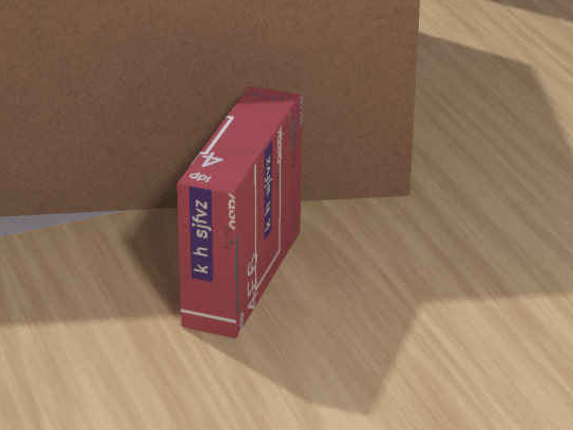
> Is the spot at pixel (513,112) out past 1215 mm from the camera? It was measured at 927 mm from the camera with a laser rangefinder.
no
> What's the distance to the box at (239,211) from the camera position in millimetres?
730 mm
